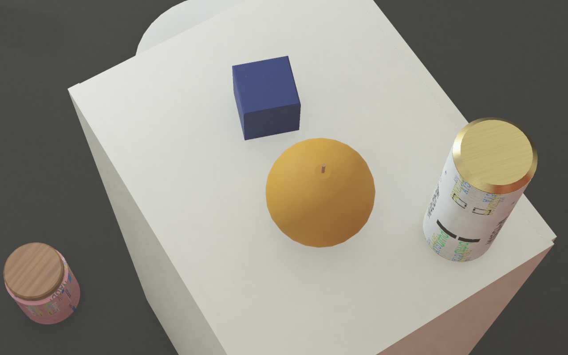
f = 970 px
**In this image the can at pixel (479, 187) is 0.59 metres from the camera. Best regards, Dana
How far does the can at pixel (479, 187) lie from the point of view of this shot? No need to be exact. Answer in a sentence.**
That's 0.59 metres.

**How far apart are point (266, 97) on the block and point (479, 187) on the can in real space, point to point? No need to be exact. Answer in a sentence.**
I get 0.19 metres.

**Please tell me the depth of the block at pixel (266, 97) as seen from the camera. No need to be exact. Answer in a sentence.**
That's 0.71 metres.

